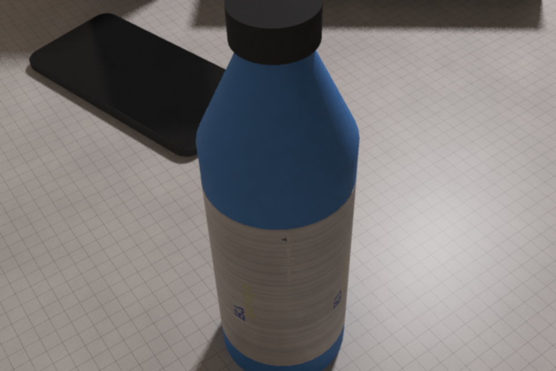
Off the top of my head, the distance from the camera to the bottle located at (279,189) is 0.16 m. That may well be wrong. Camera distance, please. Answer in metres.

around 0.233 m

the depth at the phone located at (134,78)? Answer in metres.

around 0.472 m

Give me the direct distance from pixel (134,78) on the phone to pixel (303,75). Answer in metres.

around 0.273 m

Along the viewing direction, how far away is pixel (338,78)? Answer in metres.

around 0.48 m

